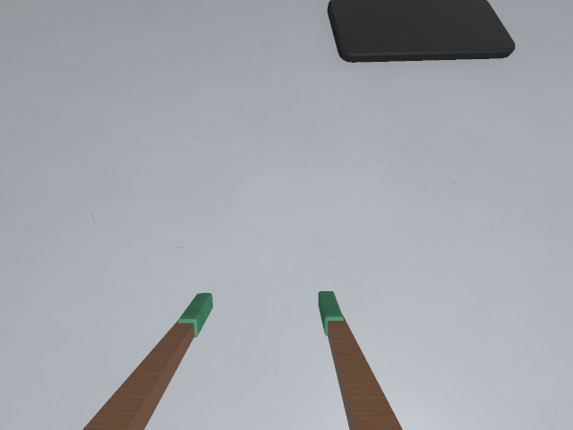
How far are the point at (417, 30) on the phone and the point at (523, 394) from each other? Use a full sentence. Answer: Between the point at (417, 30) on the phone and the point at (523, 394), the distance is 9.9 inches.
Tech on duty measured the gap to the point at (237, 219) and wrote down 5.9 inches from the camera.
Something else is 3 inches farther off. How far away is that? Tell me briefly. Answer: That would be 8.9 inches.
